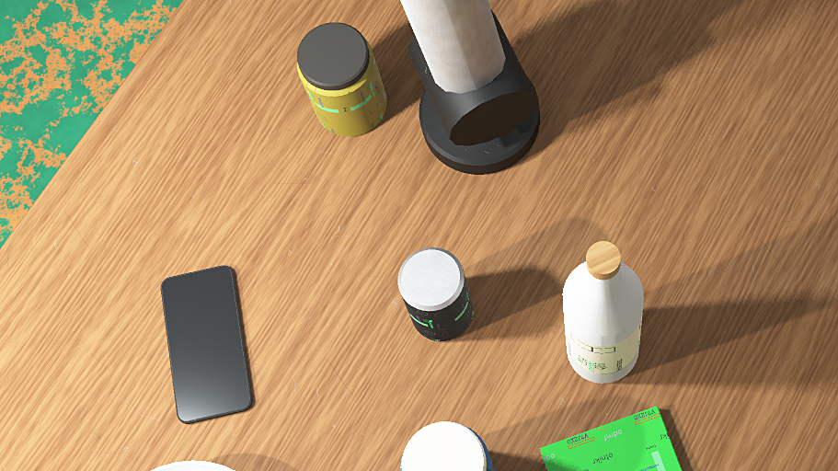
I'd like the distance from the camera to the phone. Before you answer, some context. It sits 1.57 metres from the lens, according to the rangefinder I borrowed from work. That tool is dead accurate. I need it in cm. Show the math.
Distance: about 157.0 cm (your figure)
There's nothing to calculate: the depth is 157.0 cm.
